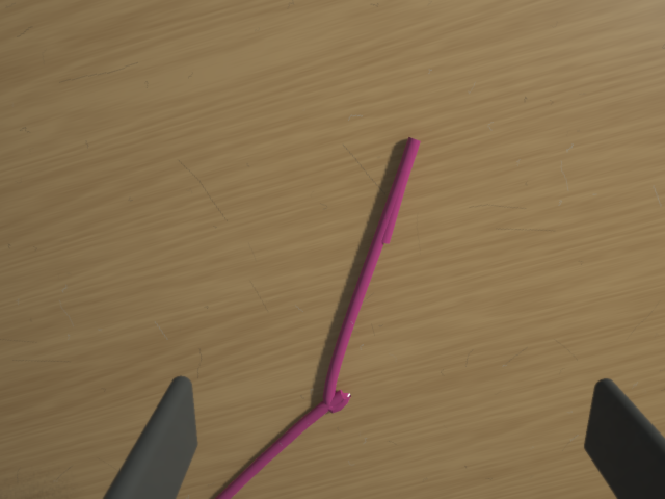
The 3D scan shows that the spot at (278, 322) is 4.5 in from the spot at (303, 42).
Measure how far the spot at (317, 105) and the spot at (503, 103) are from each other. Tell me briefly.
The spot at (317, 105) and the spot at (503, 103) are 2.9 in apart.
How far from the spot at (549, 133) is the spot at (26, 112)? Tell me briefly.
Straight-line distance, the spot at (26, 112) to the spot at (549, 133): 8 in.
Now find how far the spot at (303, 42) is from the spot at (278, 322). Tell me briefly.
Measured in 3D, the distance from the spot at (278, 322) to the spot at (303, 42) is 4.5 in.
